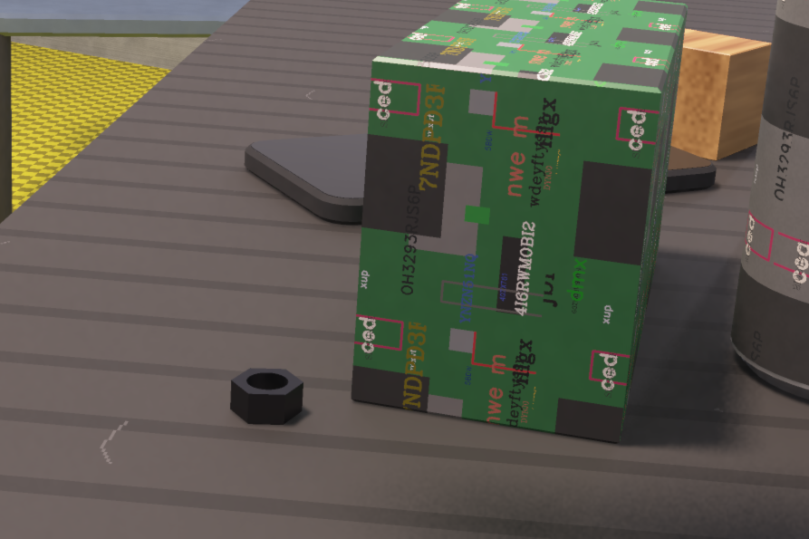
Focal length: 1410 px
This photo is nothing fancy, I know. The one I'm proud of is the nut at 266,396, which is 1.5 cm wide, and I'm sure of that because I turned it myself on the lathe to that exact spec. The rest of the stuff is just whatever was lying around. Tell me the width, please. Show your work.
Actual size ≈ 1.5 cm (given)
No estimate is needed, so the answer is 1.5 cm.
